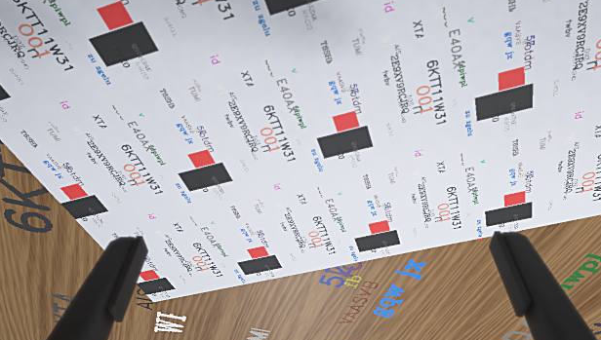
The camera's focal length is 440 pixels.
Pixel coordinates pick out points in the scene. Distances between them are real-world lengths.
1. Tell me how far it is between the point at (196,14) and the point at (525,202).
About 17.3cm apart.
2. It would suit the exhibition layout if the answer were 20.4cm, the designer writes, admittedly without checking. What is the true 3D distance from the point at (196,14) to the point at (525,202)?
roughly 17.3cm
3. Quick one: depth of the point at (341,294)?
The camera is 26.4cm from the point at (341,294).
